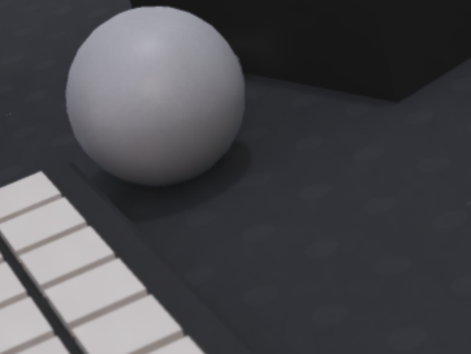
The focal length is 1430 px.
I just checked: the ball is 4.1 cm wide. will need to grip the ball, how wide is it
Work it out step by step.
Real span: about 4.1 cm (from the question)
Answer: 4.1 cm
